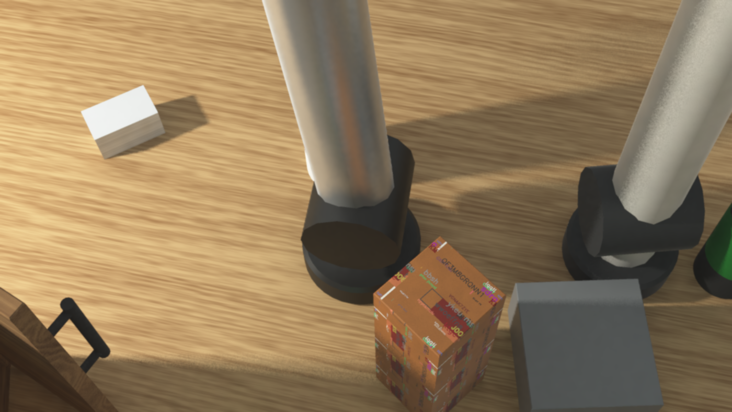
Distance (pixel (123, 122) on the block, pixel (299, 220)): 0.22 metres
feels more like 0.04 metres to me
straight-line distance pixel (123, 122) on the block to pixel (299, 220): 0.22 metres
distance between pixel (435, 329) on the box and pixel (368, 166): 0.15 metres
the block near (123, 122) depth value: 0.96 metres
